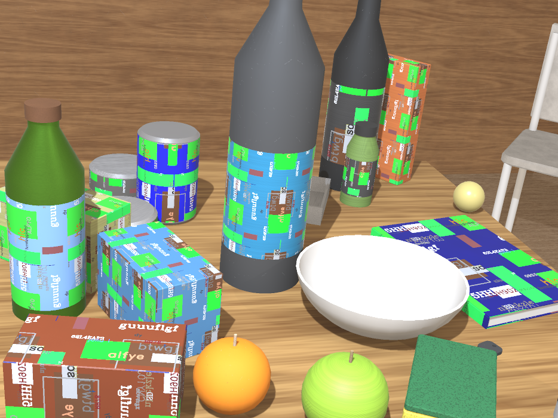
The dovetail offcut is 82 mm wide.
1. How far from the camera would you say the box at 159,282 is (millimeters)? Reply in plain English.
Roughly 624 mm from the viewpoint.
